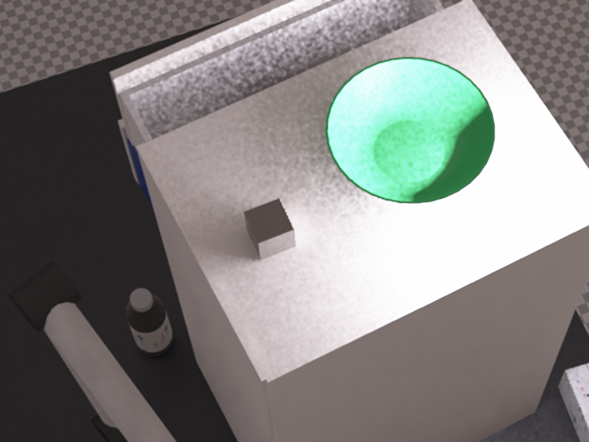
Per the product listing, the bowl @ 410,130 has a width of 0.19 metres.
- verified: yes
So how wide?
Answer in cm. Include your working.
Actual size = 19.0 cm (your figure)
No estimate is needed, so the answer is 19.0 cm.
